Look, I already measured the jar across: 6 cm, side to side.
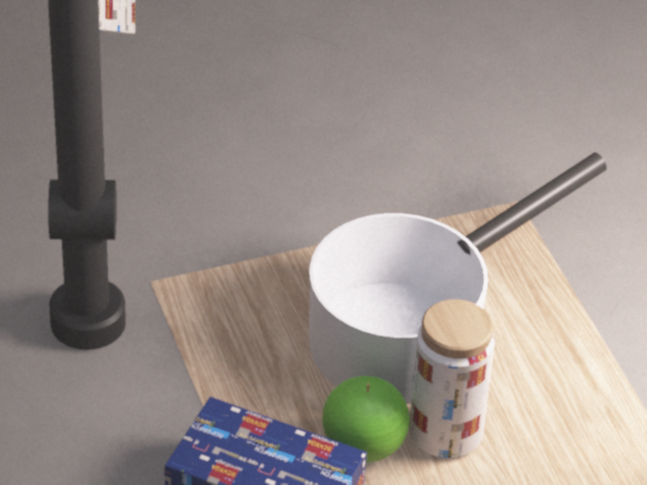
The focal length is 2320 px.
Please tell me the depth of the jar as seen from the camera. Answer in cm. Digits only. 183
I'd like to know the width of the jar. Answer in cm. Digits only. 6
